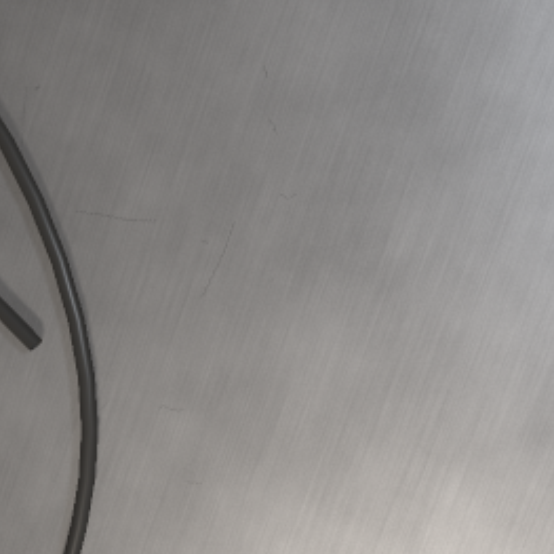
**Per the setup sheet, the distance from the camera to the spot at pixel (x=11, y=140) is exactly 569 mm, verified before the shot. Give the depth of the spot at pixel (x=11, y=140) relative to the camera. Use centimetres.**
That's 56.9 cm.

